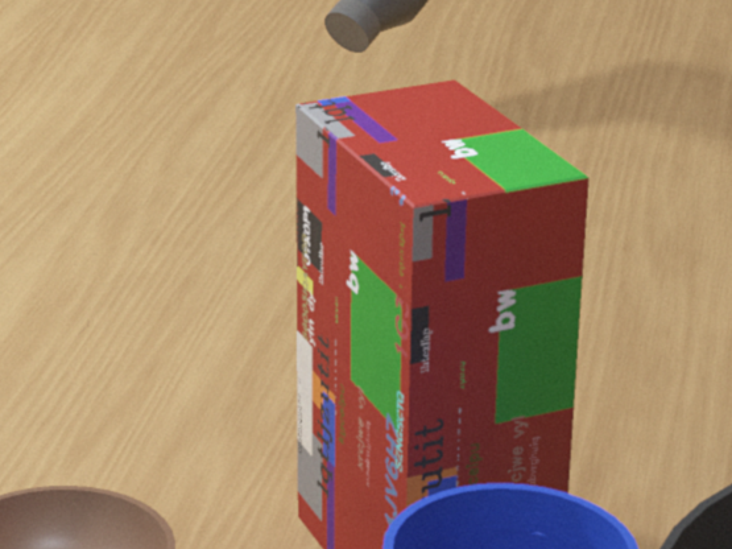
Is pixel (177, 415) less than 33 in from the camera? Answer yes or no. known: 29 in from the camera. yes
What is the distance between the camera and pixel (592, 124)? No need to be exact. about 39 in
